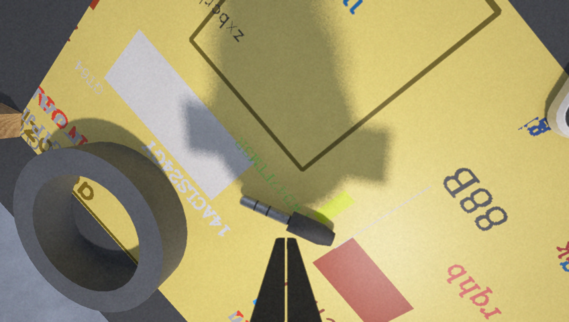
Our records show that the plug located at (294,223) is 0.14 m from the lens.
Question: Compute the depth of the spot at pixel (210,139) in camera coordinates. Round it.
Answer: approximately 0.15 m

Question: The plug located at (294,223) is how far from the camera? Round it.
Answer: 0.14 m

